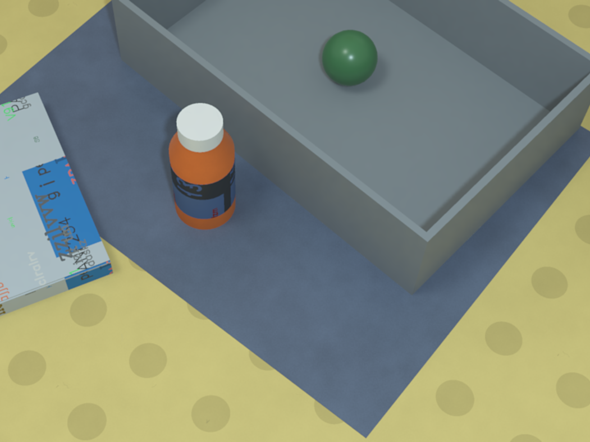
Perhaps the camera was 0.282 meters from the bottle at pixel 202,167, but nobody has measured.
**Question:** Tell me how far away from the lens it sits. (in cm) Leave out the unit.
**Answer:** 69.1

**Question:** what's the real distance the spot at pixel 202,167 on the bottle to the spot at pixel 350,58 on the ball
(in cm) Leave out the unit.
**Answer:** 16.6

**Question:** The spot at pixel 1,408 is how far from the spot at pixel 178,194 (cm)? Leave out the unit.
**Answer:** 18.5

